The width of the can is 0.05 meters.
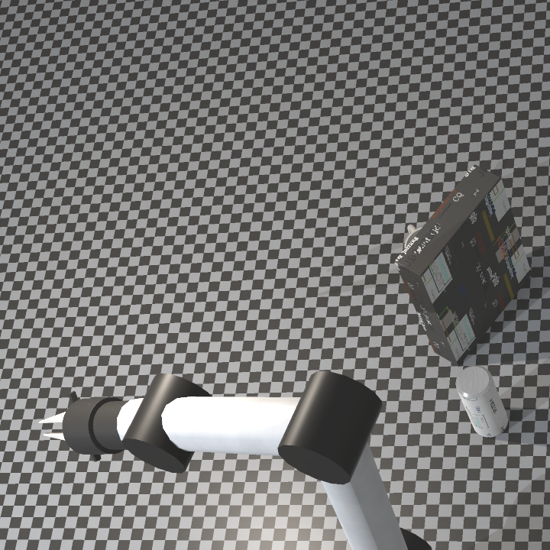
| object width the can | 0.05 meters |
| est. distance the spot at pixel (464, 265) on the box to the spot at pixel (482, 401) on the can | 0.19 meters |
